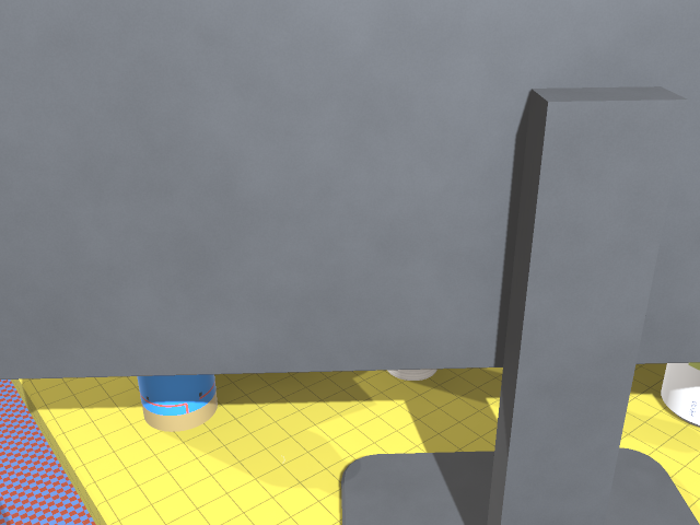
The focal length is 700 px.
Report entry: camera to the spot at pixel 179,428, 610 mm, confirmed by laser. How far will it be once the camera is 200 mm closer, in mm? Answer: 410
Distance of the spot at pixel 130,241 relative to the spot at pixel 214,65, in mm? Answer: 104
